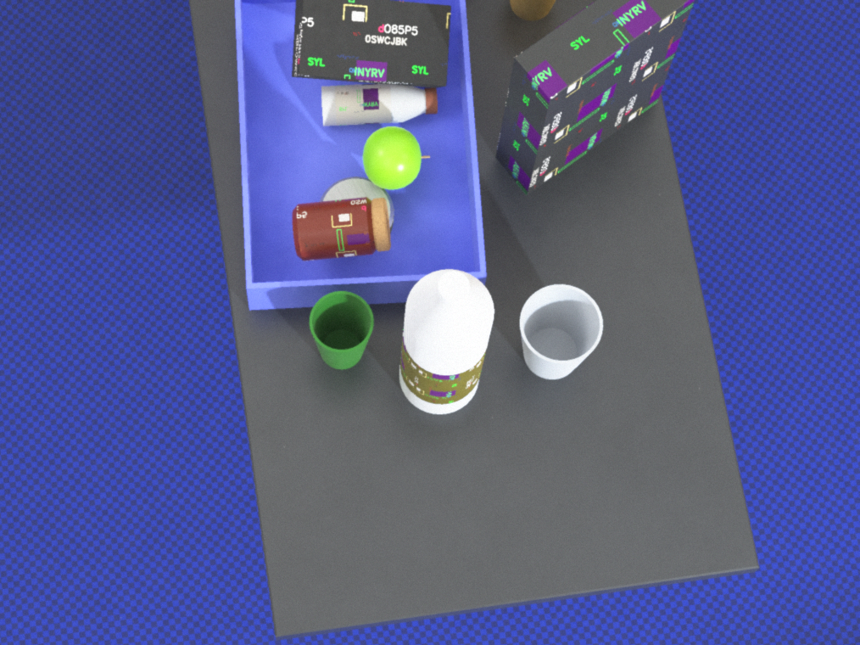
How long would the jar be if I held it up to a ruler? Somewhere around 0.1 m.
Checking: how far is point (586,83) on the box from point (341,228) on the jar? About 0.31 m apart.
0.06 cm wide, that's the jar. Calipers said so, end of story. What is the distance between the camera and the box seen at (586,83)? The box seen at (586,83) sits about 2.1 m away.
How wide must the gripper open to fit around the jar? About 0.06 m, going by the photo. Is 0.06 cm a typo?
